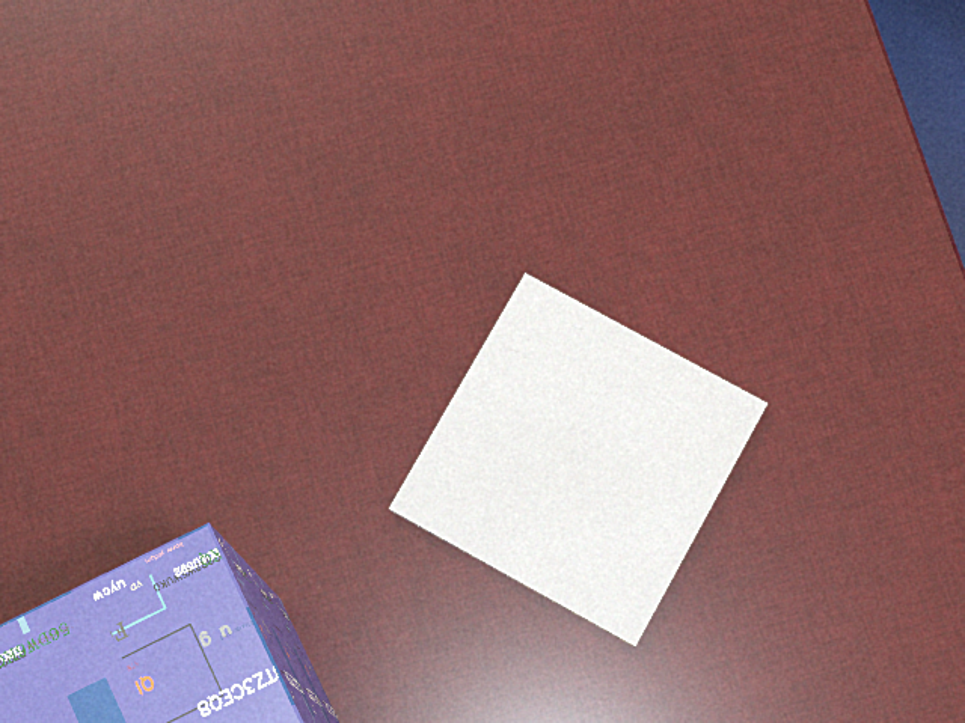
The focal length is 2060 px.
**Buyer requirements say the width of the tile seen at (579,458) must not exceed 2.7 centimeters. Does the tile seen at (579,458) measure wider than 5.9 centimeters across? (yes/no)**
Yes

